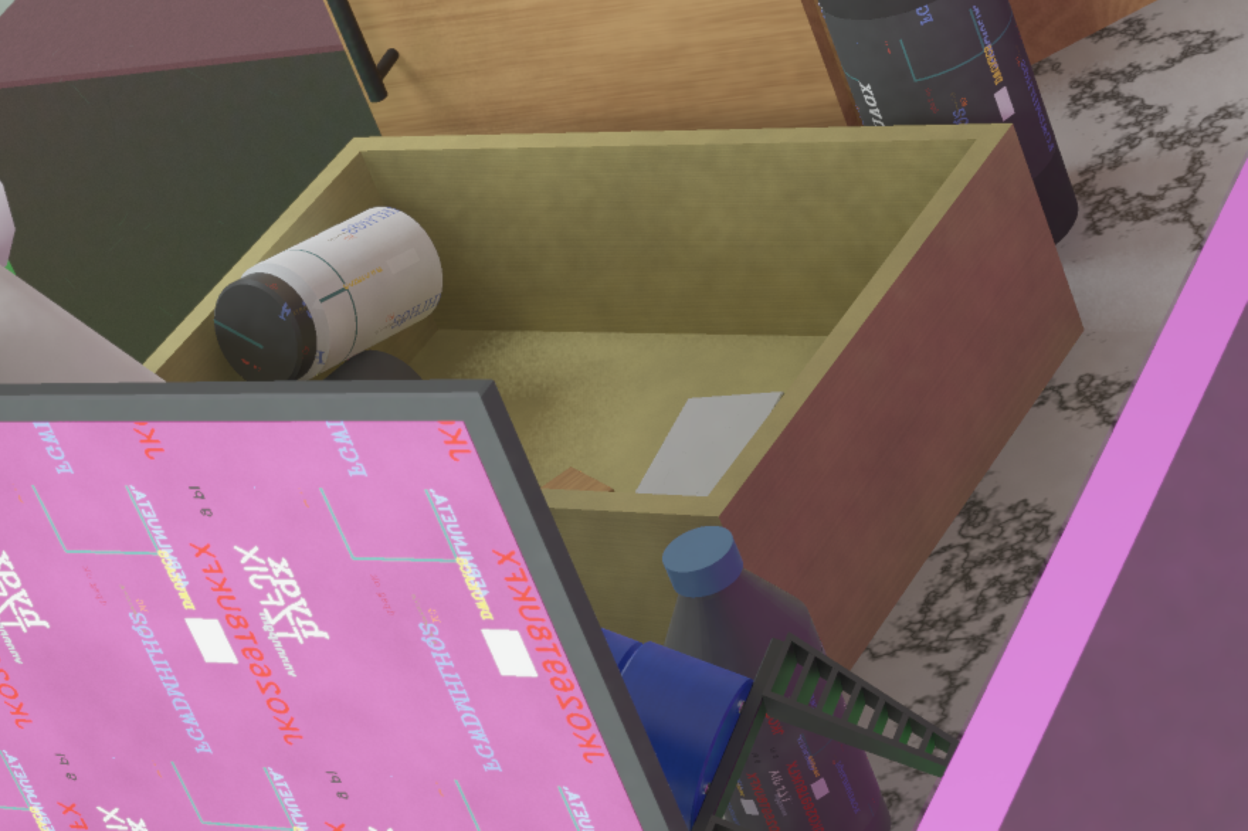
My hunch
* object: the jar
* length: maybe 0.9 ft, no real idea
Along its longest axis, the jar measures 0.4 ft.
